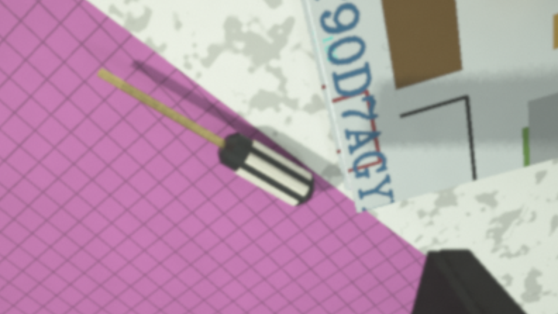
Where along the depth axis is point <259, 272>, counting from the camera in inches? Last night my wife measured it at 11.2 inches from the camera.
11.2 inches
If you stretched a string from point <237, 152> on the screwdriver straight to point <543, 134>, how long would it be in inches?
5.9 inches
